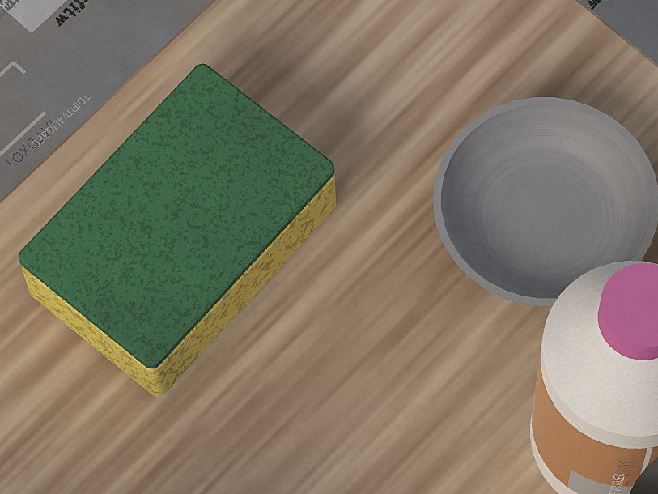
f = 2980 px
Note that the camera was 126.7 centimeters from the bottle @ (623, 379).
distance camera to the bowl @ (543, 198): 144.9 centimeters
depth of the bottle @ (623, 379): 126.7 centimeters
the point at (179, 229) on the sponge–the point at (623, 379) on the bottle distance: 24.5 centimeters
